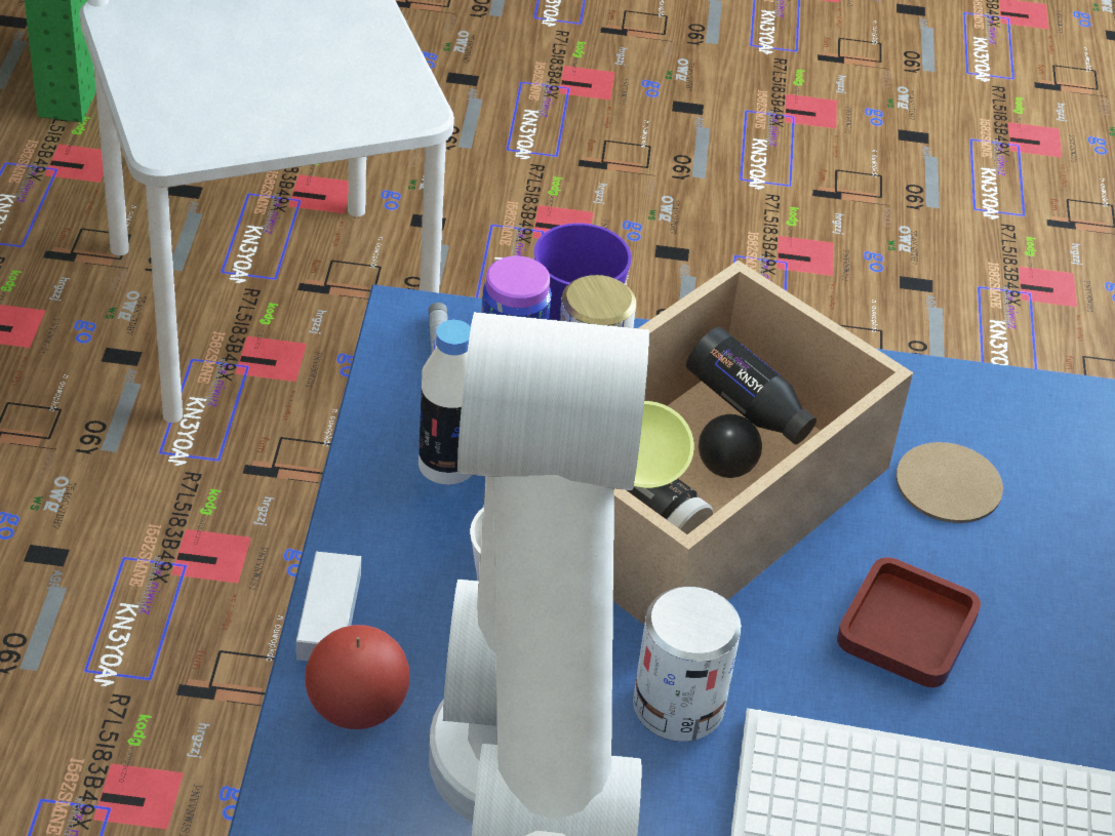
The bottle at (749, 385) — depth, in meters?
1.89

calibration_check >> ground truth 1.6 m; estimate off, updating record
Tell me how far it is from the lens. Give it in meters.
1.6

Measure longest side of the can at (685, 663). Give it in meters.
0.11

